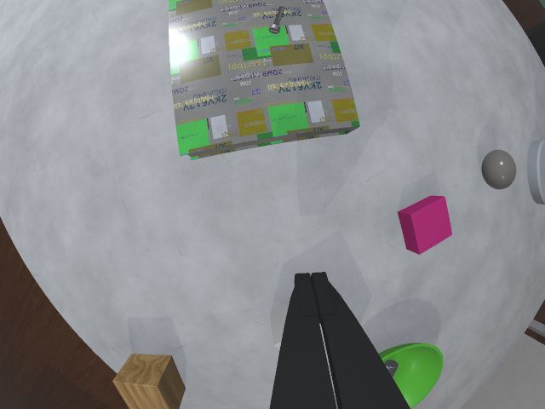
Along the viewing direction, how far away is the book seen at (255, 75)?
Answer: approximately 14.5 centimetres
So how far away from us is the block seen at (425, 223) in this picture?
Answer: approximately 16.6 centimetres
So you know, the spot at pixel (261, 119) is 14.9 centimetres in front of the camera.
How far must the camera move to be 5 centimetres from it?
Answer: 9.9 centimetres
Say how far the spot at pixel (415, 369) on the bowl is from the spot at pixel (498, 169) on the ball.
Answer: approximately 22.1 centimetres
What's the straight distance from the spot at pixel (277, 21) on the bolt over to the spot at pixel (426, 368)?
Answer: approximately 34.5 centimetres
